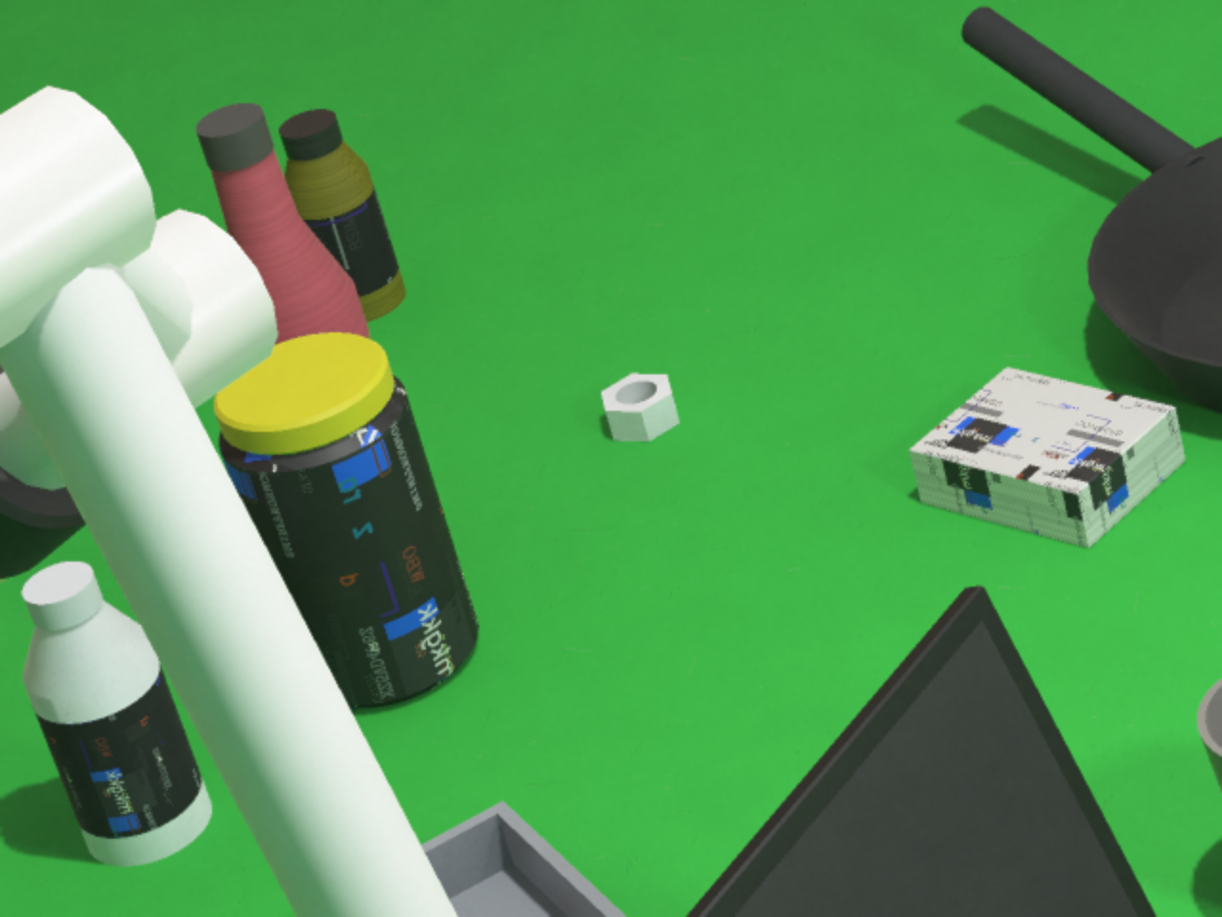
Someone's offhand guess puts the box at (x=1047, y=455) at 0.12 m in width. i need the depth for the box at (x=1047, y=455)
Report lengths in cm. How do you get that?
Actual size ≈ 10.1 cm
Opposite edges: (934, 428), (1157, 483)
Size in the image = √((1157 - 934)² + (483 - 428)²) = 230 px
Focal length ≈ 3810 px
Distance from the camera = focal length · actual size / size in the image = 3810 · 10.1 / 230 = 167.3 cm
